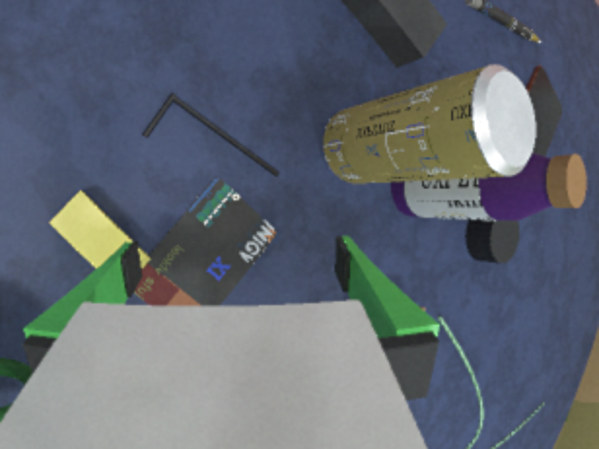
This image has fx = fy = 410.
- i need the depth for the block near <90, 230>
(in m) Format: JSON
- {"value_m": 0.192}
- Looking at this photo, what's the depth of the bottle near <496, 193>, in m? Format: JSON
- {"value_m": 0.224}
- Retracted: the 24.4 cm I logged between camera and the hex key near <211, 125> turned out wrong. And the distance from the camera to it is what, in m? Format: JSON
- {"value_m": 0.237}
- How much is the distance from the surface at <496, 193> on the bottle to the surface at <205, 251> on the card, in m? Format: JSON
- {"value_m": 0.176}
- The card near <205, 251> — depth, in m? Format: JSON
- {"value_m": 0.244}
